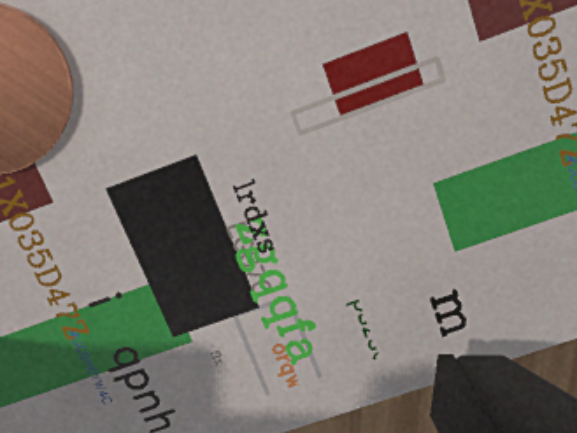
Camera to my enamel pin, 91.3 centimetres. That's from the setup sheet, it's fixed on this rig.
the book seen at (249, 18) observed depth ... 9.8 centimetres
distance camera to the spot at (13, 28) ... 9.3 centimetres
